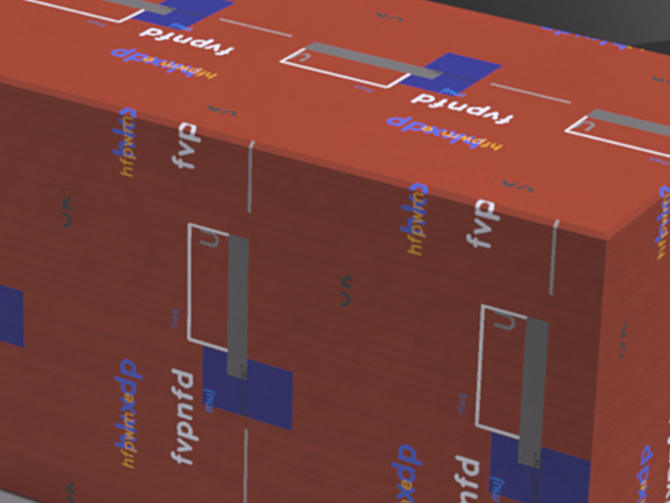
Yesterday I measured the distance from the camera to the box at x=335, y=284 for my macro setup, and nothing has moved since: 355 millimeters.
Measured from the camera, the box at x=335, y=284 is 355 millimeters away.
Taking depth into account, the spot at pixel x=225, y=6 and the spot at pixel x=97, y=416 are 60 millimeters apart.
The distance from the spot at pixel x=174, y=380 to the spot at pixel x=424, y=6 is 66 millimeters.
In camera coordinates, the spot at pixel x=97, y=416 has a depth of 384 millimeters.
